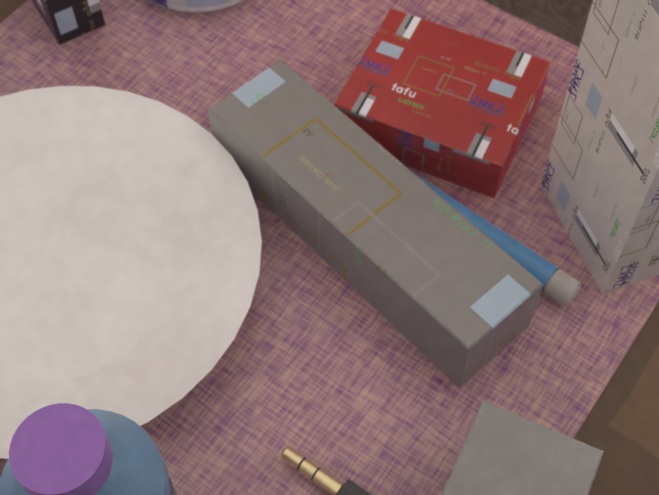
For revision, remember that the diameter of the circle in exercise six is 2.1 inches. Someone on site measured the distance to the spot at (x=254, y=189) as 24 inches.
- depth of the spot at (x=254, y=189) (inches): 24
